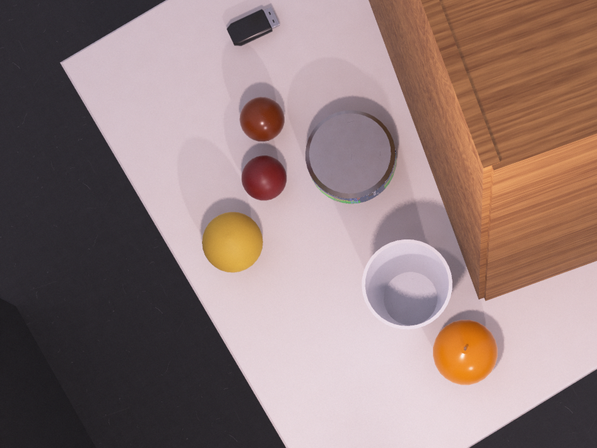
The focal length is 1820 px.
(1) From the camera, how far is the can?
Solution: 5.6 ft
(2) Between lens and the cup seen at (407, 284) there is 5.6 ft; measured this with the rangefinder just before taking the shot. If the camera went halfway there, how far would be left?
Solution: 2.8 ft
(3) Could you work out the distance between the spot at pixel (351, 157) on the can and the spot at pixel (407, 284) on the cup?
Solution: 0.4 ft
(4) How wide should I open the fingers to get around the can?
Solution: 0.3 ft
